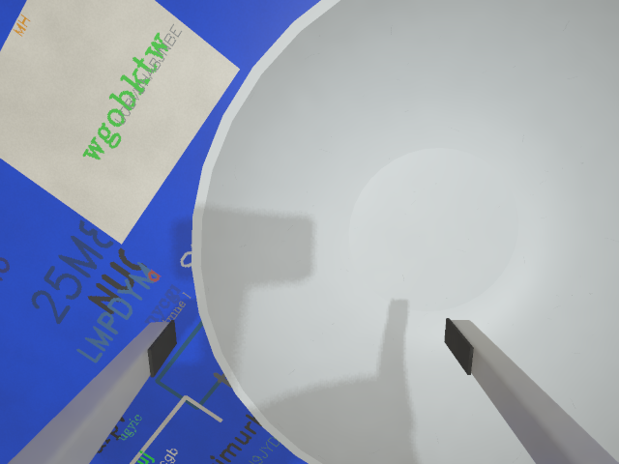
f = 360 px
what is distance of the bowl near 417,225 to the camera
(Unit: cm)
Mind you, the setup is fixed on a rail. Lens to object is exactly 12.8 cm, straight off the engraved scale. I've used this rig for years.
12.8 cm
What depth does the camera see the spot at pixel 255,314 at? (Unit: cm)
about 11 cm
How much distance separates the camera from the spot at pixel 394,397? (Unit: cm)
about 12.5 cm
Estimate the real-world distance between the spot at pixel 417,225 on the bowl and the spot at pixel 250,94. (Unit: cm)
about 7.6 cm
